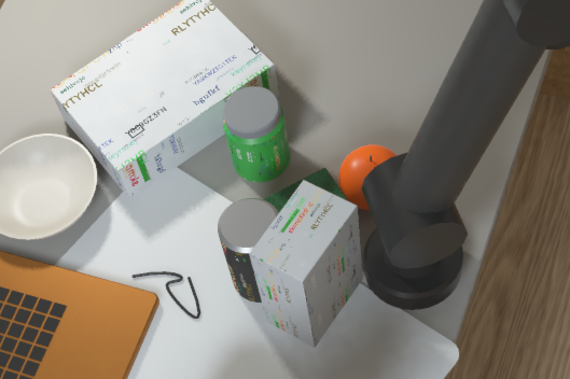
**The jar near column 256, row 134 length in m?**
0.113 m

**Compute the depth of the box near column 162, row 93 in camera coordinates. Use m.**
1.266 m

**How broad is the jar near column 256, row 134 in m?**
0.067 m

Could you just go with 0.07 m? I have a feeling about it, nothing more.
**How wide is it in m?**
0.067 m

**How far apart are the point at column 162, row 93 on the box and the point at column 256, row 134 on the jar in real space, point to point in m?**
0.155 m

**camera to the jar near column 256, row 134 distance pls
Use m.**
1.172 m

